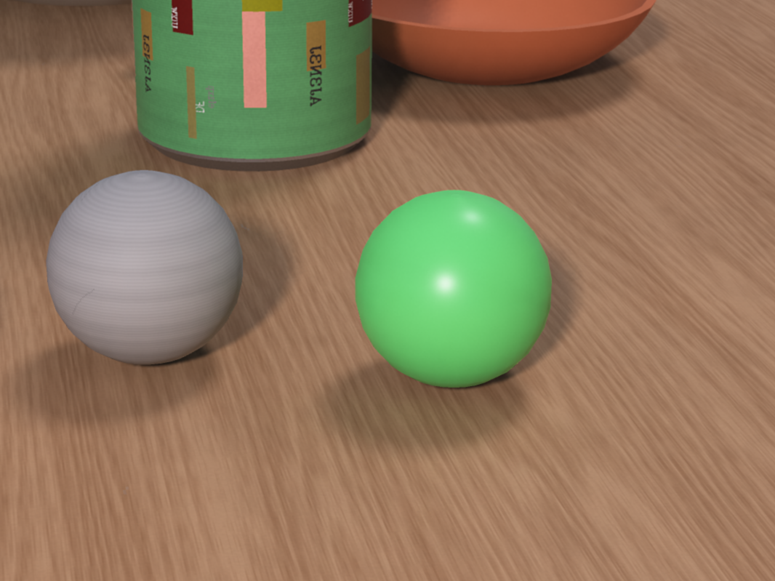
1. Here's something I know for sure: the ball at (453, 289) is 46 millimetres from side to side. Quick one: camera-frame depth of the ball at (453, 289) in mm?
407 mm.
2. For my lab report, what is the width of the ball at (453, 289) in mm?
46 mm.
